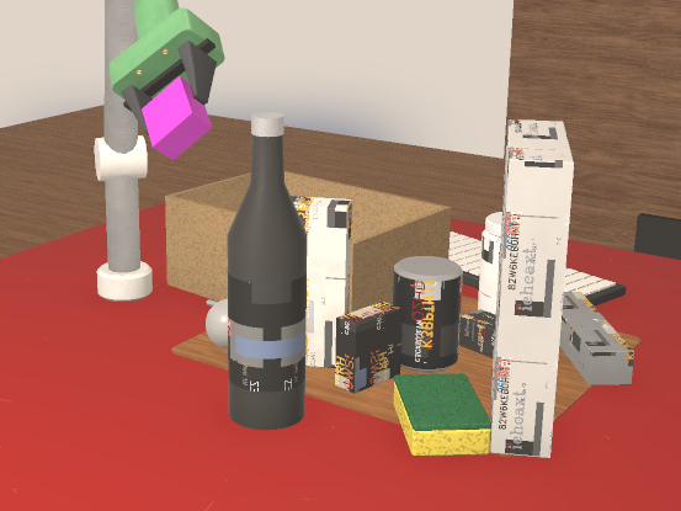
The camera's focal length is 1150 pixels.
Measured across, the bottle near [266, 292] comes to 73 mm.
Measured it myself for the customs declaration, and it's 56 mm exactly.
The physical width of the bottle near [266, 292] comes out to 56 mm.
